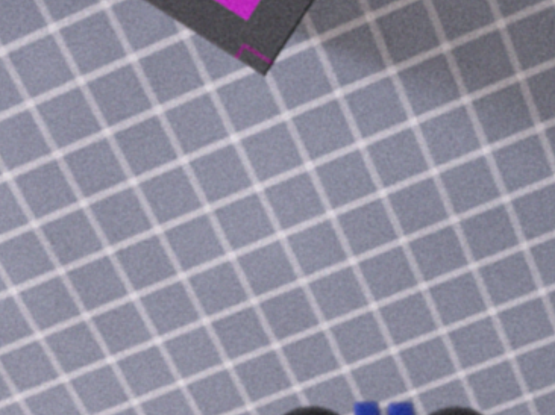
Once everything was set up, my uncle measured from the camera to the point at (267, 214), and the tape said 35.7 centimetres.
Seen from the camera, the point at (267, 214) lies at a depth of 35.7 centimetres.
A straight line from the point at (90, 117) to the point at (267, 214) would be 7.3 centimetres long.
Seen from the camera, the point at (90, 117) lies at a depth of 34.7 centimetres.
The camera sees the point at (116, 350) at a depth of 37.6 centimetres.
